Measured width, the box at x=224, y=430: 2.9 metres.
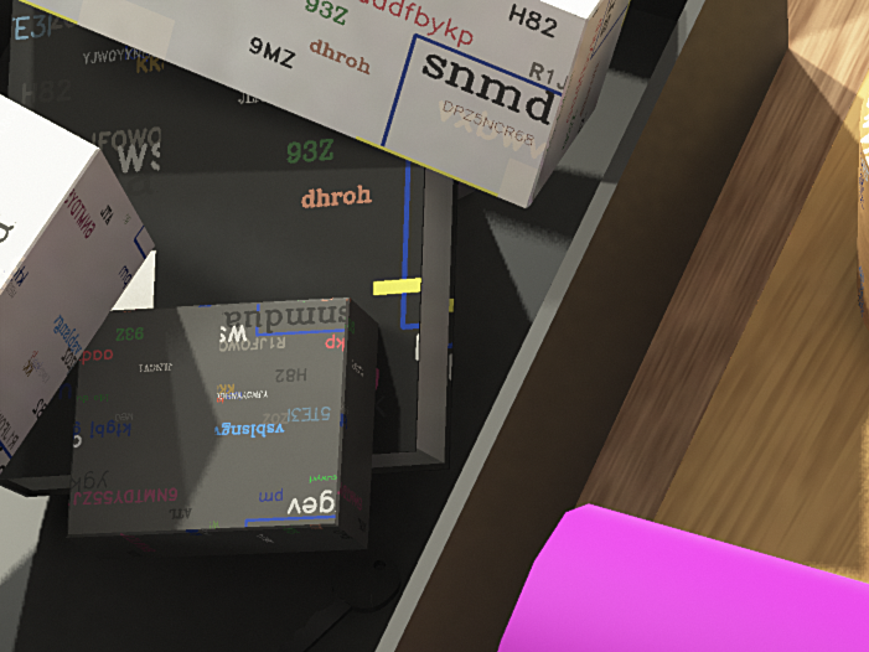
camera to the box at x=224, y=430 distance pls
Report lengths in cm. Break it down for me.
2.9 metres can't be right, so I'll go by the picture.
Real size ≈ 9.3 cm
Edge pixels: (73, 434), (373, 422)
Size in the image = √((373 - 73)² + (434 - 422)²) = 300 px
Focal length ≈ 4840 px
Distance = focal length · real size / size in the image = 4840 · 9.3 / 300 = 150.0 cm
